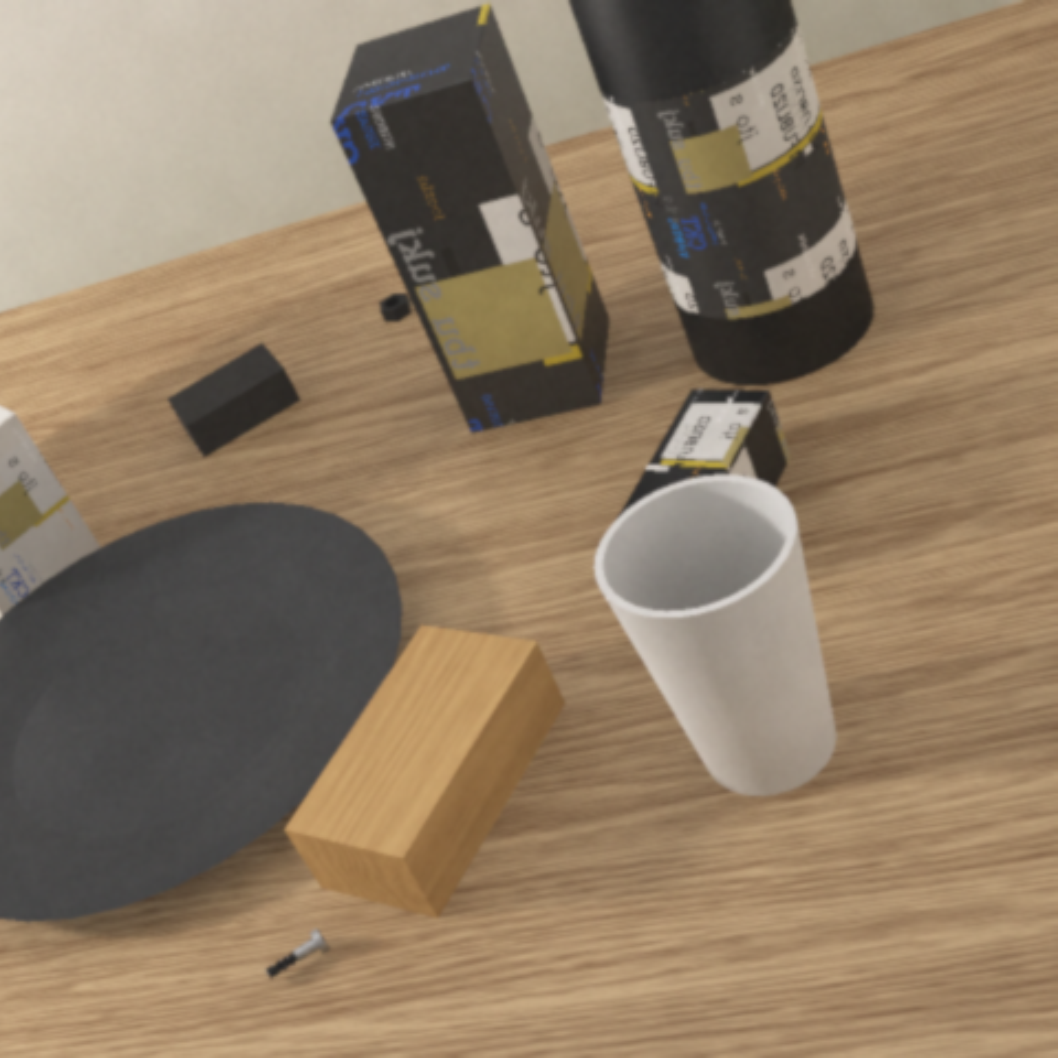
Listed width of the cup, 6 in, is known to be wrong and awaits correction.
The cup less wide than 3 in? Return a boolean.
true
